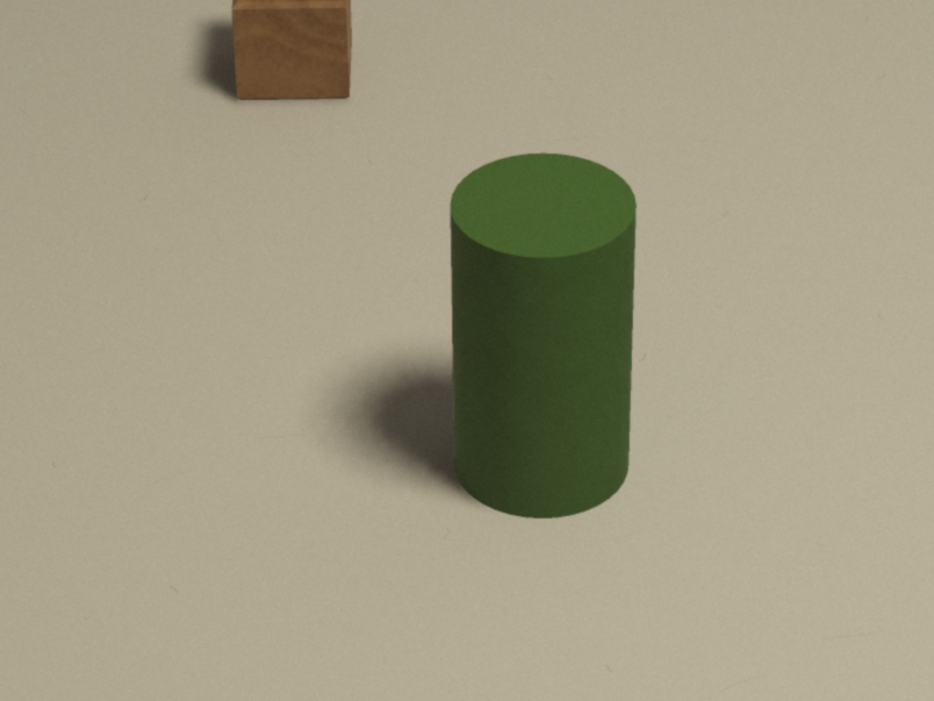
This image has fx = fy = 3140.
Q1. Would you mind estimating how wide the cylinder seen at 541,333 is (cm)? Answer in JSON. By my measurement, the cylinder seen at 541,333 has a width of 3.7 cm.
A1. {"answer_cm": 3.7}

